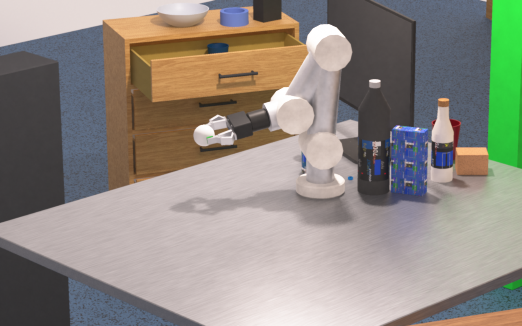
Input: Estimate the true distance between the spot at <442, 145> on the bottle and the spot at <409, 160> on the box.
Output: The distance is about 0.5 feet.
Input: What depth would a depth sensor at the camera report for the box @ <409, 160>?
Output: It's roughly 15.8 feet from the lens.
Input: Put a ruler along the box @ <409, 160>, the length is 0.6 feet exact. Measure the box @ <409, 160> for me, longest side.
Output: 0.6 feet end to end.
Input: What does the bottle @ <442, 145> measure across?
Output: 0.2 feet
